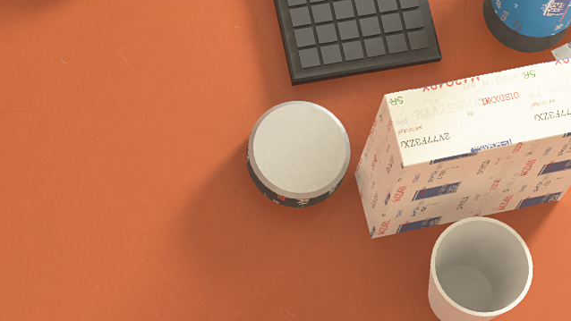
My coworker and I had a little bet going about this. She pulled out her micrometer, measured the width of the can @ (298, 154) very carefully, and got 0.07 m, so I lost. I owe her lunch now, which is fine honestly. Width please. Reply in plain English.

0.07 m

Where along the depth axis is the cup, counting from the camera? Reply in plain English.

1.49 m from the camera.

